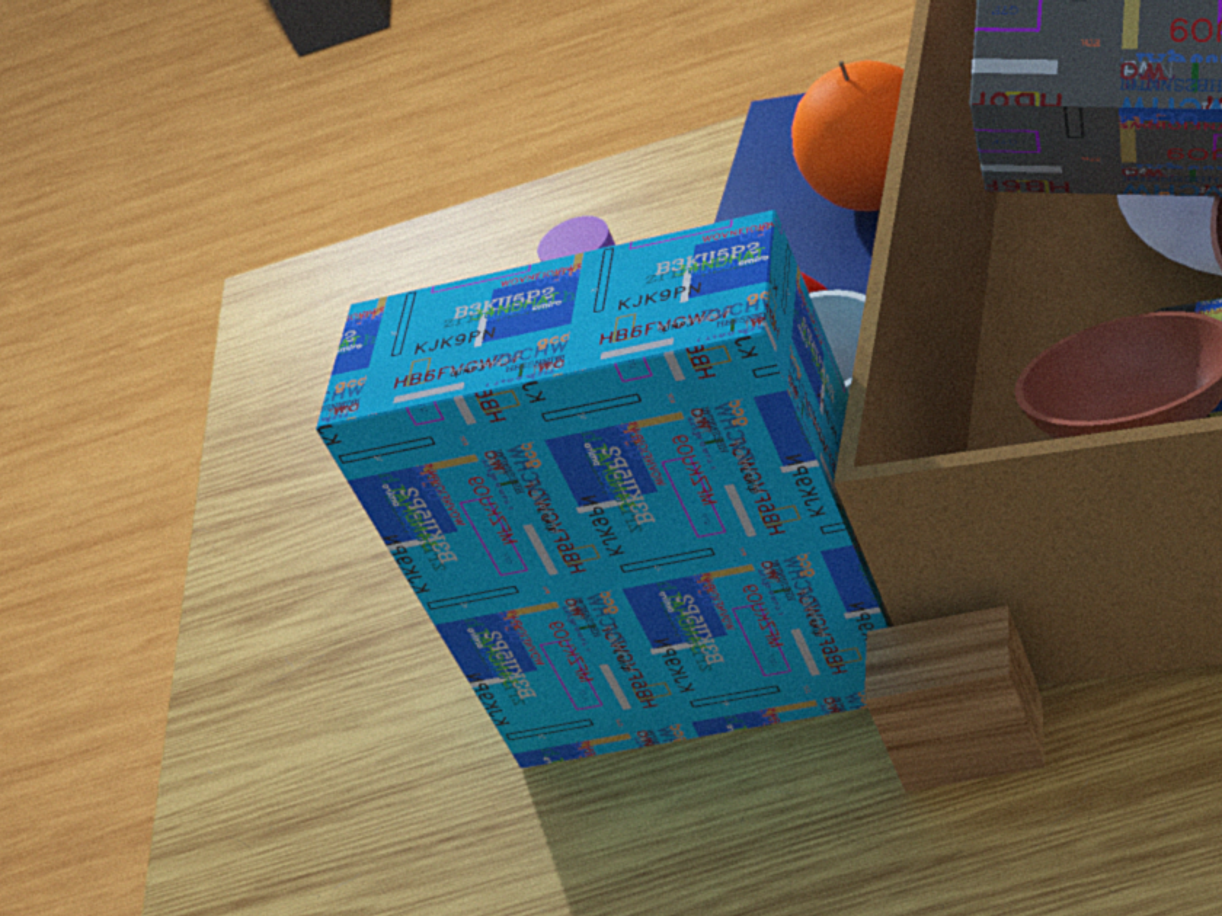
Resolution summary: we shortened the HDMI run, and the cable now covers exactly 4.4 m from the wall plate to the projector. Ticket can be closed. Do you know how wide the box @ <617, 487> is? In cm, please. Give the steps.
Depth ≈ 92.7 cm
Opposite edges: (391, 553), (839, 454)
Apparent span = √((839 - 391)² + (553 - 454)²) = 459 px
Focal length ≈ 2500 px
True span = depth · apparent span / focal length = 92.7 · 459 / 2500 = 17.0 cm
